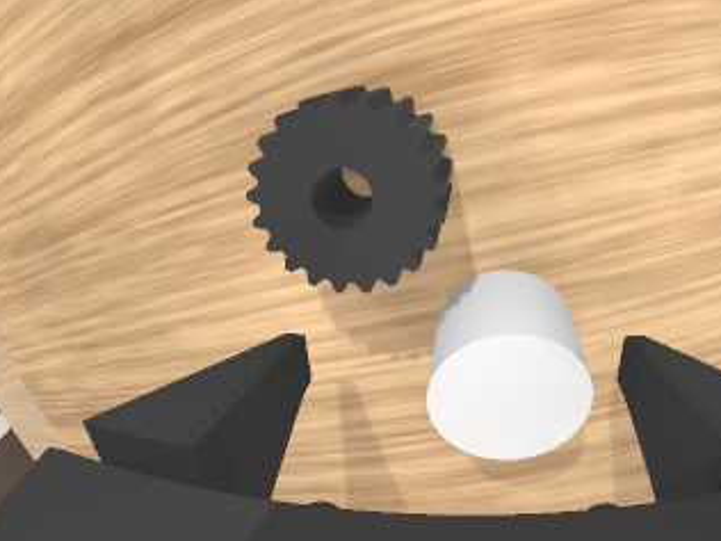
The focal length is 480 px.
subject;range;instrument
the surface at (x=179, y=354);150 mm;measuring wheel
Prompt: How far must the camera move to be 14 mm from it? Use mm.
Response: 136 mm

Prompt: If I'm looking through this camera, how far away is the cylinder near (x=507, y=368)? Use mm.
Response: 91 mm

